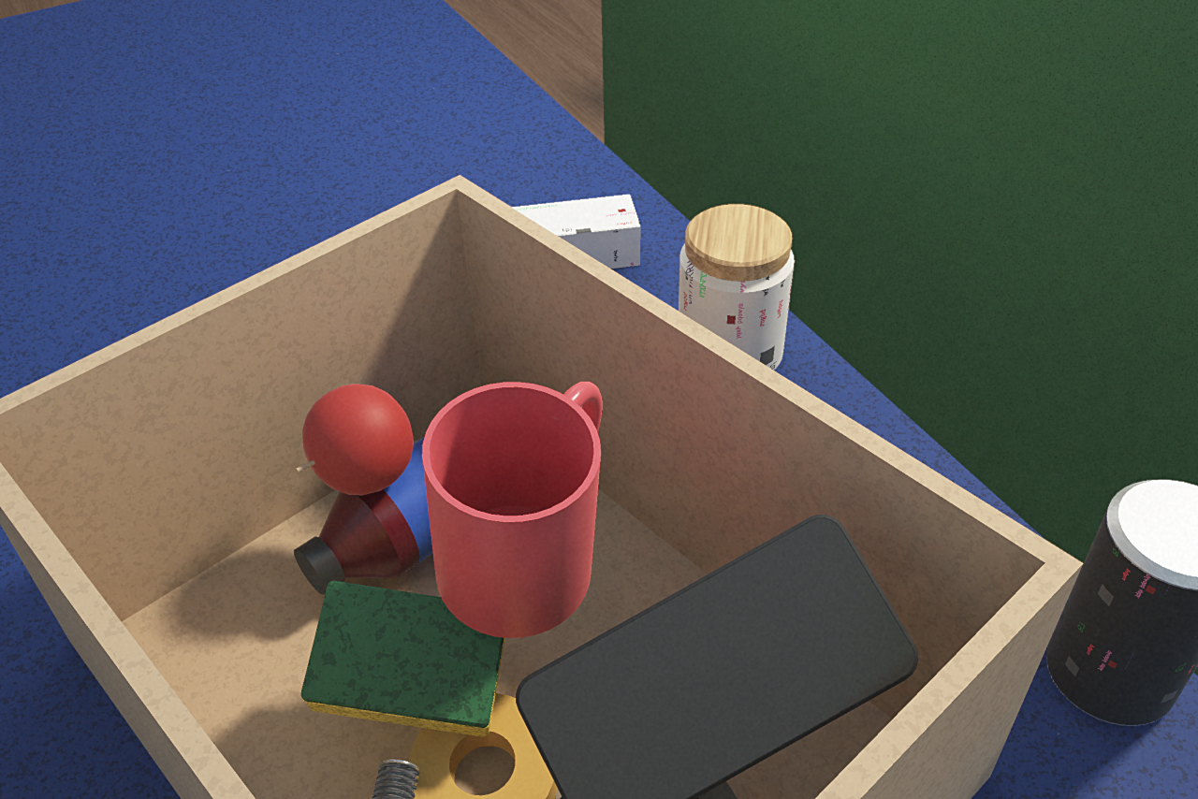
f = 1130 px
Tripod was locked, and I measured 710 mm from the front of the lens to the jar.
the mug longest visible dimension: 121 mm.
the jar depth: 710 mm.
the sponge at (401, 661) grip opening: 61 mm.
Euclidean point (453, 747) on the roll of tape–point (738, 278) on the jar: 334 mm.
